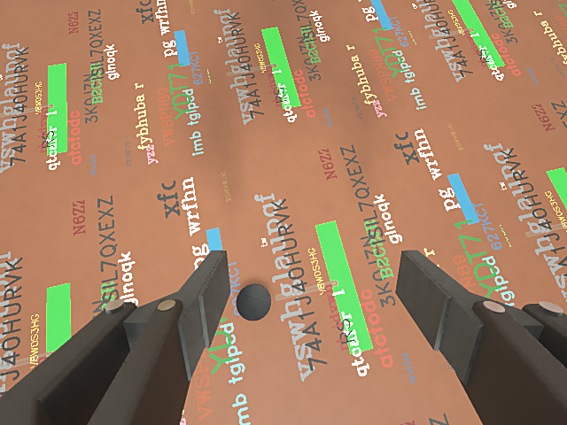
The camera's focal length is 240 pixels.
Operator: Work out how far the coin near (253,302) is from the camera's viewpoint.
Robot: about 140 mm
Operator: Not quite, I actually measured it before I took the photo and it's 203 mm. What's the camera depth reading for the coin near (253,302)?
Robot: 203 mm
